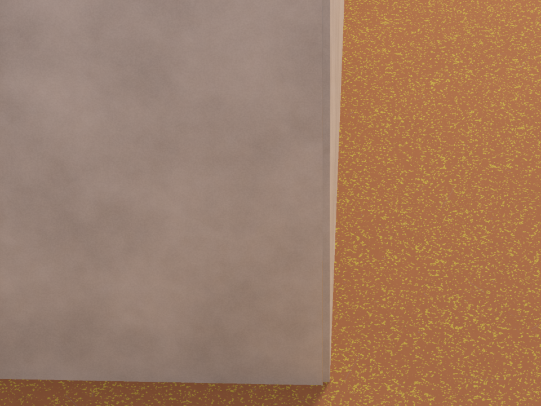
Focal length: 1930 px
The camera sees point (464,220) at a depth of 110 cm.
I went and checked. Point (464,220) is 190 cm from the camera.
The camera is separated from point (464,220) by 190 cm.
